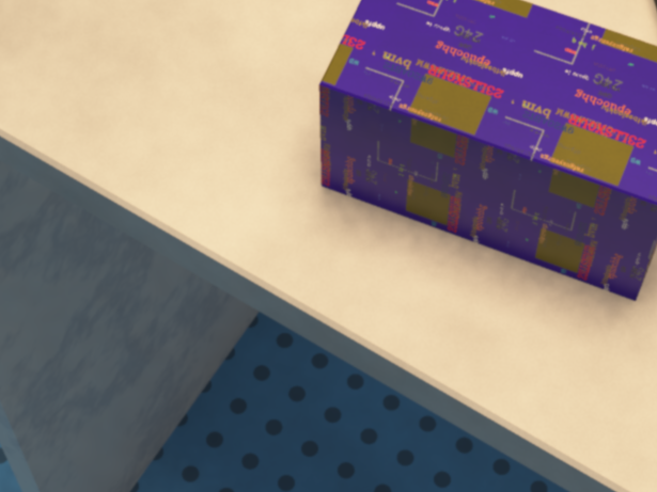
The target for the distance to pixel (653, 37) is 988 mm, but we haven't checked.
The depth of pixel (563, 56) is 685 mm.
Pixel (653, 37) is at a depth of 780 mm.
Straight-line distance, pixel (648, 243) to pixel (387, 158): 102 mm.
